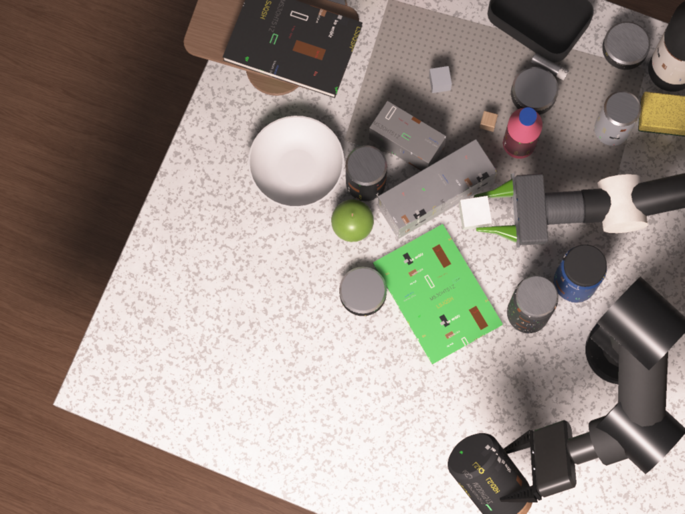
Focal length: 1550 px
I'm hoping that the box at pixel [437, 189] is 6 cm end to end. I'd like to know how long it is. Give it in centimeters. 21
